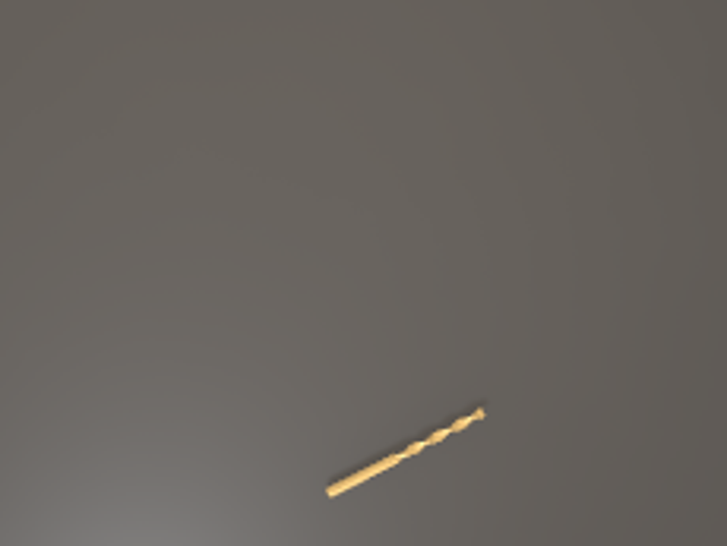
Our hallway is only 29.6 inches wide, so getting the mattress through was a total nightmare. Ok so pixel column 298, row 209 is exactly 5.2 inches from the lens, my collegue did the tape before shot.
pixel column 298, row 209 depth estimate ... 5.2 inches
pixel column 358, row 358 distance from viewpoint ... 5.6 inches
